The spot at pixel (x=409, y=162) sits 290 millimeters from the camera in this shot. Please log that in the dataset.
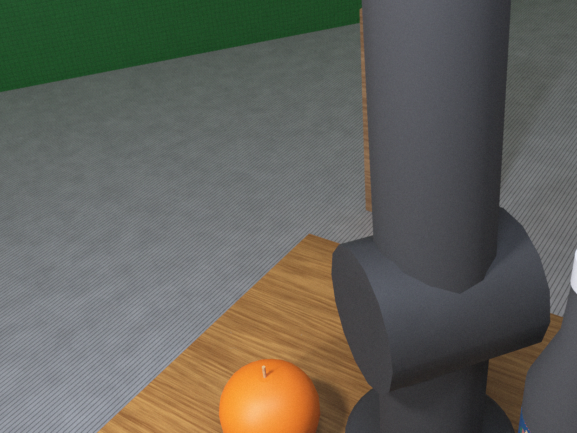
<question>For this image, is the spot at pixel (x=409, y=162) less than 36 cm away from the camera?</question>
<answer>Yes.</answer>
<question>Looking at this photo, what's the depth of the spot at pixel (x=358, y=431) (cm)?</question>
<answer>Approx. 41.7 cm.</answer>
